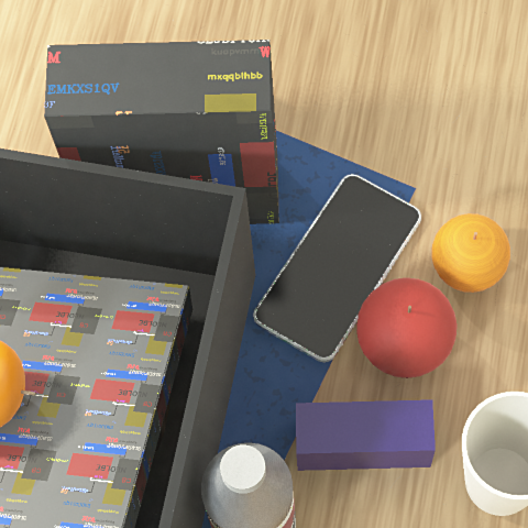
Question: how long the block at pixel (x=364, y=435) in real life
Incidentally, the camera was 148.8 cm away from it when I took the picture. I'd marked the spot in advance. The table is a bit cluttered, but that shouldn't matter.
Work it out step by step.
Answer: Distance = 148.8 cm, as given
Opposite edges: (296, 436), (433, 433)
Span in the image = sqrt((433 - 296)^2 + (436 - 433)^2) = 137 px
Focal length: about 1440 px
Physical span = distance * span in the image / focal length = 148.8 * 137 / 1440 = 14.2 cm
